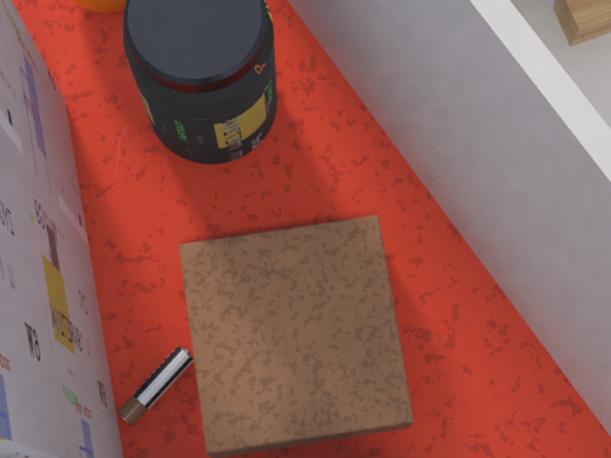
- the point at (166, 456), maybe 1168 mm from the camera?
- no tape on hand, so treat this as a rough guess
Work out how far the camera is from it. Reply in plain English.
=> The z-distance from the camera to the point at (166, 456) is 634 mm.
